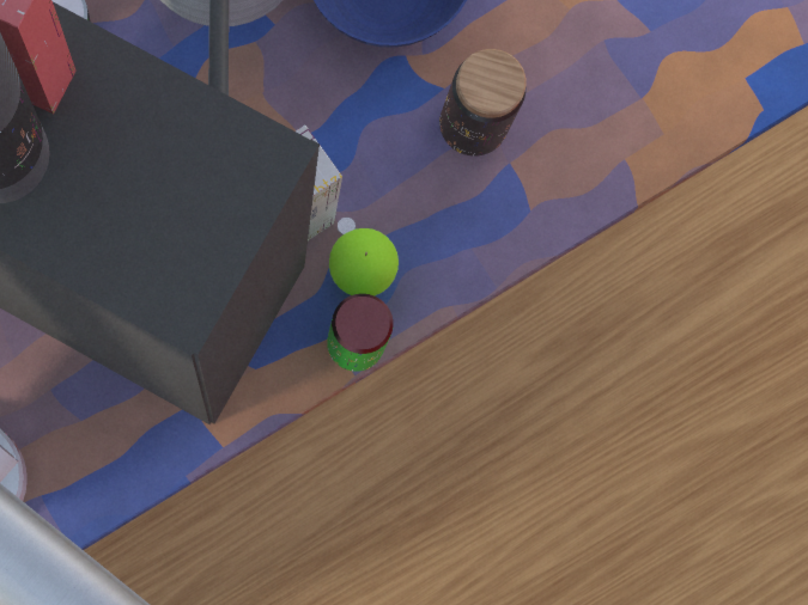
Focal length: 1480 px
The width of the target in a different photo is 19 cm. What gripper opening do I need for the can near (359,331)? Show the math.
Depth ≈ 158.3 cm
Opposite edges: (330, 325), (388, 339)
Apparent size = √((388 - 330)² + (339 - 325)²) = 60 px
Actual size = depth · apparent size / focal length = 158.3 · 60 / 1480 = 6.4 cm
